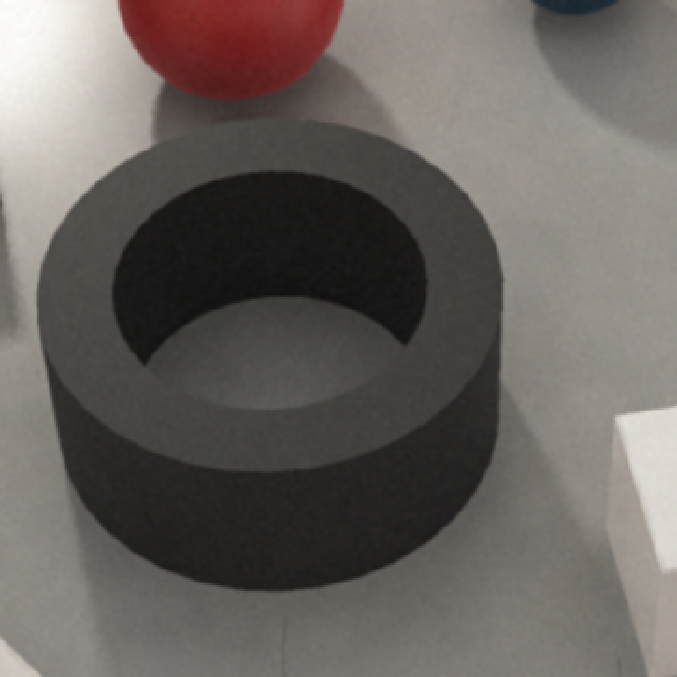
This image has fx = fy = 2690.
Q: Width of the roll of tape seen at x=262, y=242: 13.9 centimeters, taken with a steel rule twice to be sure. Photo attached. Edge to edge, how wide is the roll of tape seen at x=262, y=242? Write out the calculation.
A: Actual size ≈ 13.9 cm (as stated)
No estimate is needed, so the answer is 13.9 cm.
